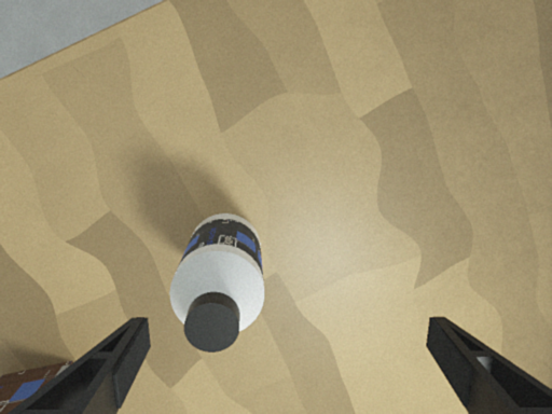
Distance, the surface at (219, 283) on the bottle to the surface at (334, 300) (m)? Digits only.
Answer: 0.157
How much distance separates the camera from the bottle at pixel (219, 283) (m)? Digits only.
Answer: 0.221
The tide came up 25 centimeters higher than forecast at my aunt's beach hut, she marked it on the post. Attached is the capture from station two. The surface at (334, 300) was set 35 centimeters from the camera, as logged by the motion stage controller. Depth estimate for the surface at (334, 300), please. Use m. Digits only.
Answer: 0.35
